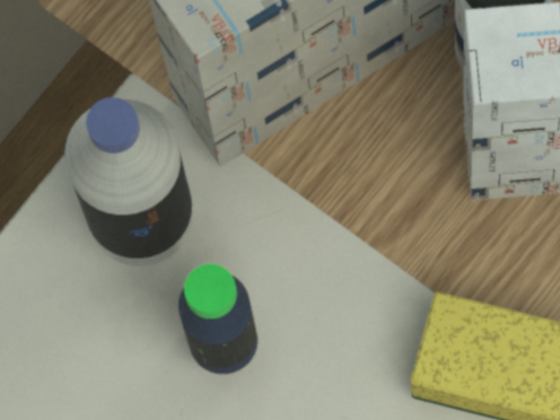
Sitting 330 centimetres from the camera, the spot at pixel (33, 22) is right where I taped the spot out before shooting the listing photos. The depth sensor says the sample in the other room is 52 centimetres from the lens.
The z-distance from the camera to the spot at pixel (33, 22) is 330 centimetres.
